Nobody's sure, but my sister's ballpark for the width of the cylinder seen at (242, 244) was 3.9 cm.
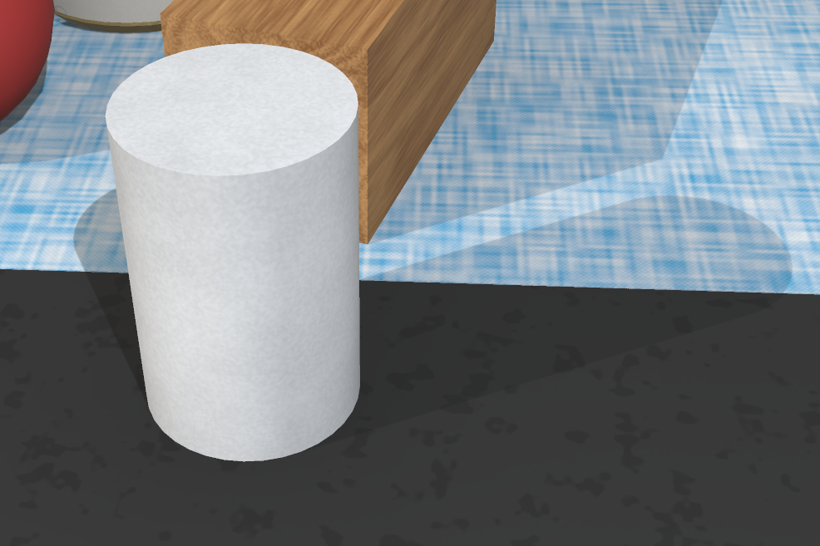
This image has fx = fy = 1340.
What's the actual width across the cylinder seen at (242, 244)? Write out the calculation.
Depth: about 21.1 cm
Opposite edges: (126, 253), (359, 251)
Size in the image = sqrt((359 - 126)^2 + (253 - 251)^2) = 233 px
Actual size = depth * size in the image / focal length = 21.1 * 233 / 1340 = 3.7 cm
